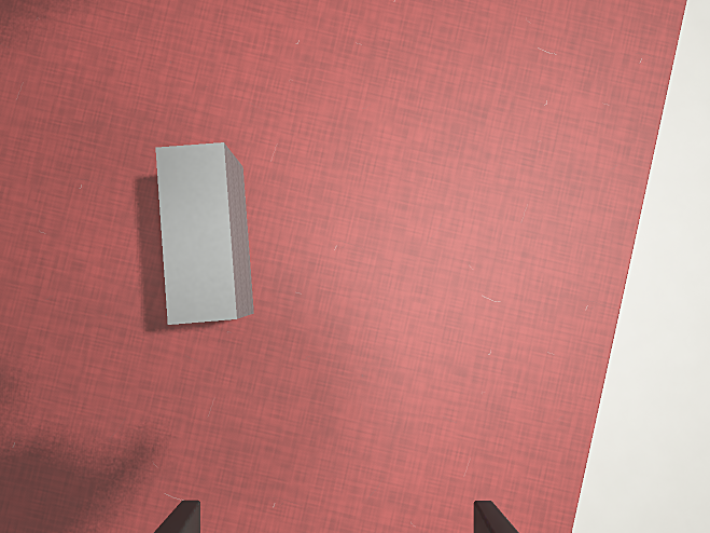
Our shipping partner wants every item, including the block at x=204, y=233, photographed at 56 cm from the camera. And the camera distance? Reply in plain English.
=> The camera is separated from the block at x=204, y=233 by 32.3 cm.
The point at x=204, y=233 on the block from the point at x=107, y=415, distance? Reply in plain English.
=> From the point at x=204, y=233 on the block to the point at x=107, y=415 it is 17.5 cm.
